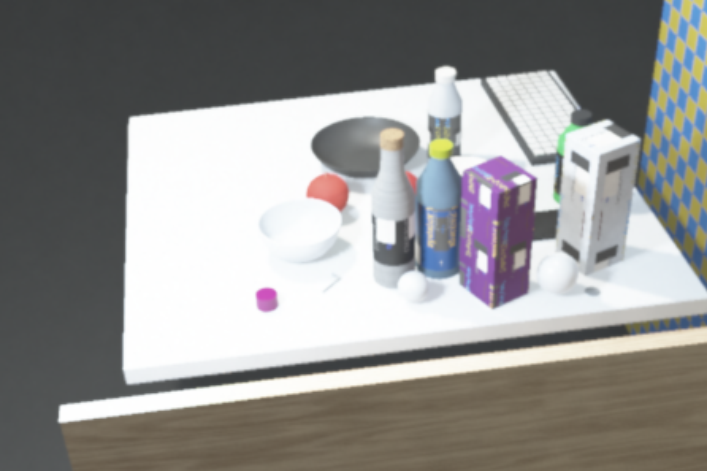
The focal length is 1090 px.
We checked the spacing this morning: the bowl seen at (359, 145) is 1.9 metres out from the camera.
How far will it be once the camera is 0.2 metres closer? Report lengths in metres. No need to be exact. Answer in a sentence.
That would be 1.7 metres.
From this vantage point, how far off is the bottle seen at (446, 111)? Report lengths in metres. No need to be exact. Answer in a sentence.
The depth is 1.8 metres.
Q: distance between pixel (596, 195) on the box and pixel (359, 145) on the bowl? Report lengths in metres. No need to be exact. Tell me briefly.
Straight line: 0.5 metres.
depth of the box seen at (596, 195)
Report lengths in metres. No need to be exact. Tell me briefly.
1.5 metres.
